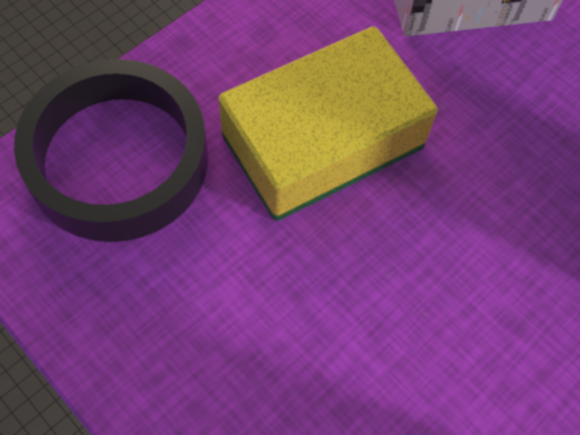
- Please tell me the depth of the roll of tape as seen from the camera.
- 16.4 inches
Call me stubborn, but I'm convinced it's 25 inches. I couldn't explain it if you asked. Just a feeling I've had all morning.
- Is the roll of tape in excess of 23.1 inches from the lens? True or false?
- false
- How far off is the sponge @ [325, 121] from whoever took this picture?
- 15 inches
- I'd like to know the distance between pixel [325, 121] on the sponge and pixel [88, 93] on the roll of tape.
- 5.1 inches
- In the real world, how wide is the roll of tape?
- 3.6 inches
